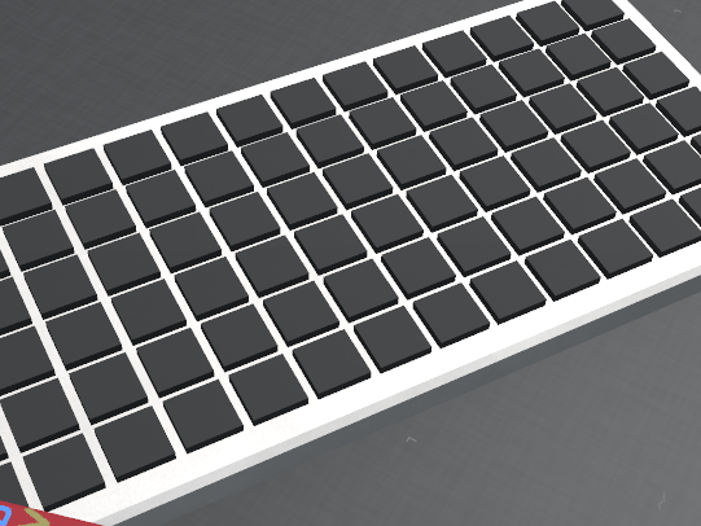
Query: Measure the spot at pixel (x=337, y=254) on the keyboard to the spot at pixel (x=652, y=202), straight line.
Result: ~101 mm.
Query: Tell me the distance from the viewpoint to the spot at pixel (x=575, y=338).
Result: ~368 mm.
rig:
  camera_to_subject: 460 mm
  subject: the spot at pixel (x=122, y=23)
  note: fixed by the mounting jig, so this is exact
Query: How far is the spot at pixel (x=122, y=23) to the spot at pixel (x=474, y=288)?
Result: ~176 mm.
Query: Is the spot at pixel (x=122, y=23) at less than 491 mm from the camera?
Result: Yes.
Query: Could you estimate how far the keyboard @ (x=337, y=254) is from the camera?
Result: ~374 mm.
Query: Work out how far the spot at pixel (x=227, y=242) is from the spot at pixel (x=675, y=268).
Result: ~135 mm.
